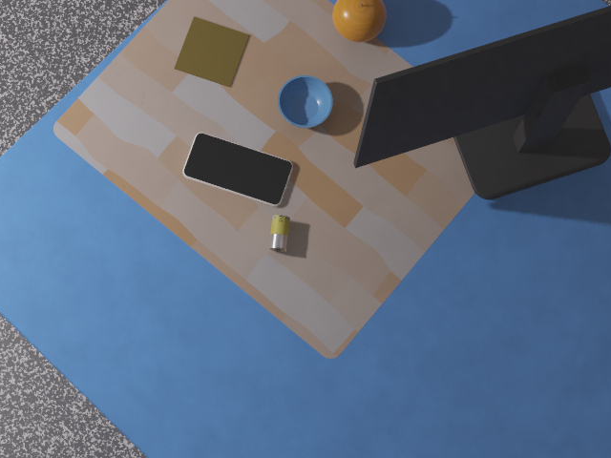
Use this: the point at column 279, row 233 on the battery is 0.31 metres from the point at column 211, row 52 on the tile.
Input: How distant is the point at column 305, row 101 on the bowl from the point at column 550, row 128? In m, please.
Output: I get 0.37 metres.
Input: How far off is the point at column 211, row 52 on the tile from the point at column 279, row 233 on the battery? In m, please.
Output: 0.31 metres, going by the figure you gave.
